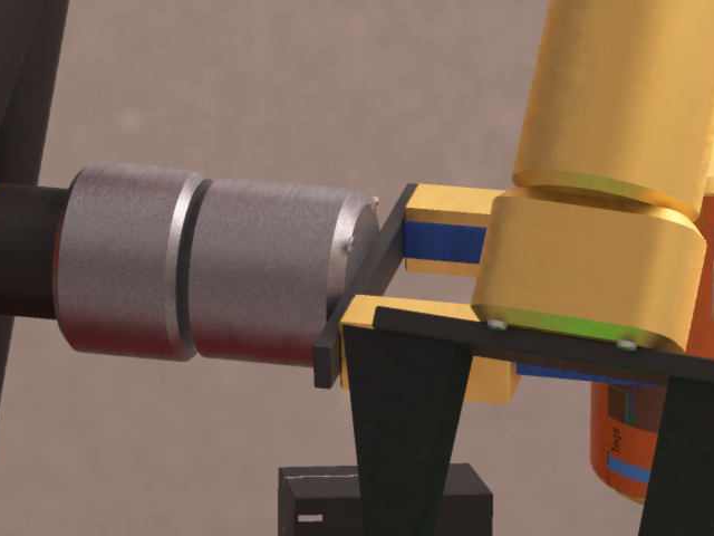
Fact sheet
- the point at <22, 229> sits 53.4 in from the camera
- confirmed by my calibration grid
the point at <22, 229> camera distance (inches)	53.4
